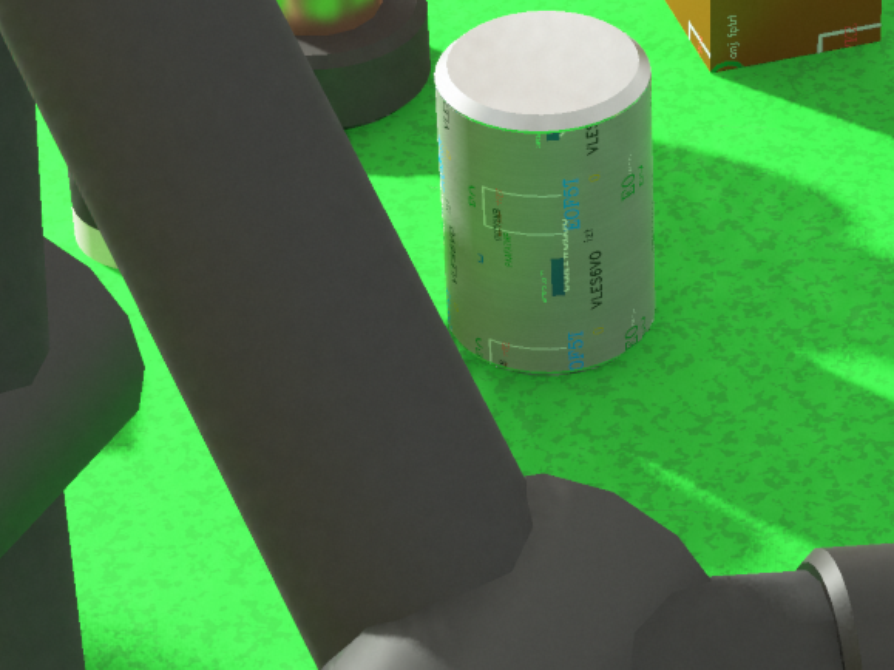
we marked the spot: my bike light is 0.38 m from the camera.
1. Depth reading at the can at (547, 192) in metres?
1.38
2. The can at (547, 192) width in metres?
0.07
